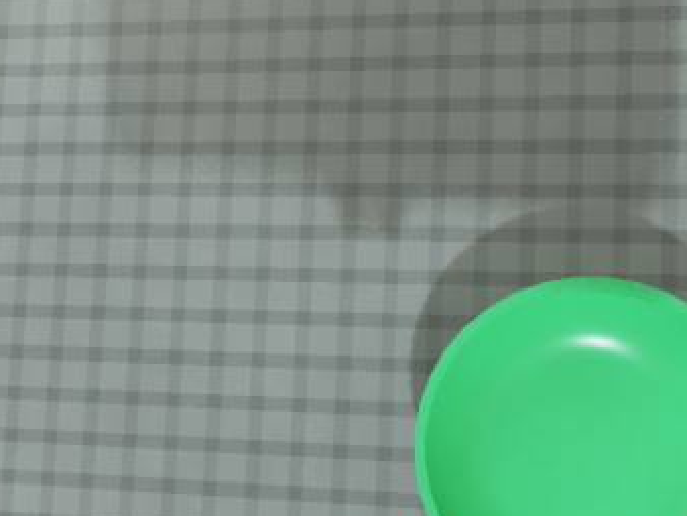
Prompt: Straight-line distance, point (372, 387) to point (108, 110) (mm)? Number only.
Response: 128

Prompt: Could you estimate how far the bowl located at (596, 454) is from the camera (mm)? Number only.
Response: 236

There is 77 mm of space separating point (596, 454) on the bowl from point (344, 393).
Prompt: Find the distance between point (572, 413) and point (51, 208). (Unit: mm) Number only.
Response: 181

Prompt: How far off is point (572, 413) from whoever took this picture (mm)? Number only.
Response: 239

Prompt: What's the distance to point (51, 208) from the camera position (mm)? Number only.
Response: 278

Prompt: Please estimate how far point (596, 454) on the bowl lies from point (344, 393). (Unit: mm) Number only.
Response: 77

